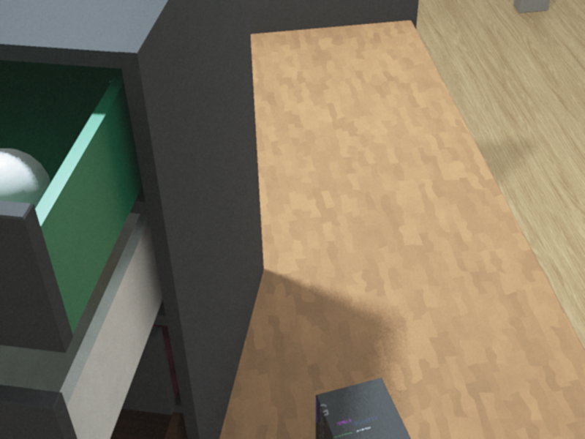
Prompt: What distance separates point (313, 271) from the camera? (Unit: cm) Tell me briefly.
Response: 101.1cm.

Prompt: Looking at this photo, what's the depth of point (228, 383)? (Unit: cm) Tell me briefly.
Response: Roughly 85.6cm from the viewpoint.

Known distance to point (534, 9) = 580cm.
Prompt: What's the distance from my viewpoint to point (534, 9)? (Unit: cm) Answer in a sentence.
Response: The depth is 580cm.

